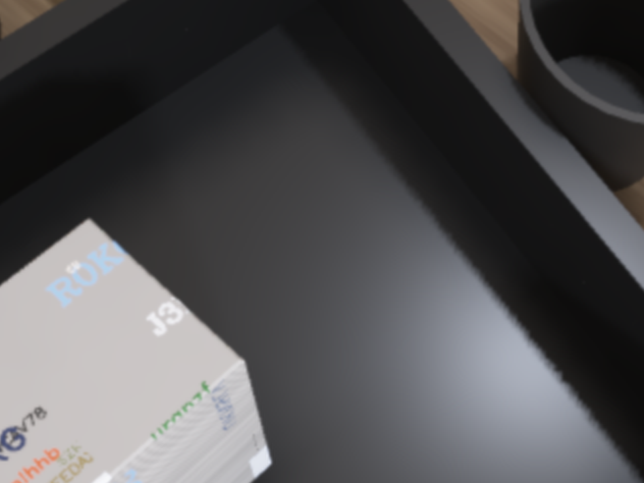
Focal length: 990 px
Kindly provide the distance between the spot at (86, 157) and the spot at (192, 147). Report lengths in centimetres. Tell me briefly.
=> That's roughly 4.3 cm.
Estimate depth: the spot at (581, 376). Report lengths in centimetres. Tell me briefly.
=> Around 37.1 cm.
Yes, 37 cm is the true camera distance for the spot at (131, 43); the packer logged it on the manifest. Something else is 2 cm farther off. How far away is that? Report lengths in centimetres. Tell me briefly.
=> Going by the figure you gave, it's 39 cm.
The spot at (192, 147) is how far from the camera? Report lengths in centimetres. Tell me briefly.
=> The depth is 40.9 cm.
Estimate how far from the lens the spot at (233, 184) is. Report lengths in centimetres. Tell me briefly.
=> The depth is 40.4 cm.
